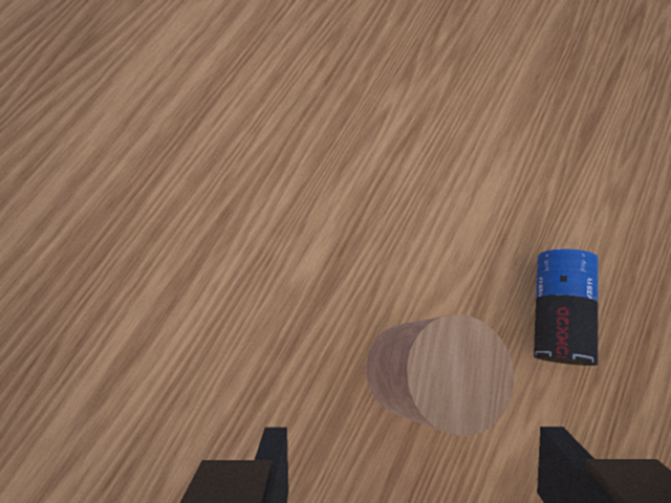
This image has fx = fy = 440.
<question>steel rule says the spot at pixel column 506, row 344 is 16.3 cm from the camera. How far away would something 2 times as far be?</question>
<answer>That comes to 32.6 cm.</answer>
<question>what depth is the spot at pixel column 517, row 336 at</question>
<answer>The depth is 16.5 cm.</answer>
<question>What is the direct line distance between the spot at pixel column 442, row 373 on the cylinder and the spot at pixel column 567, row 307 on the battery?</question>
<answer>6.4 cm</answer>
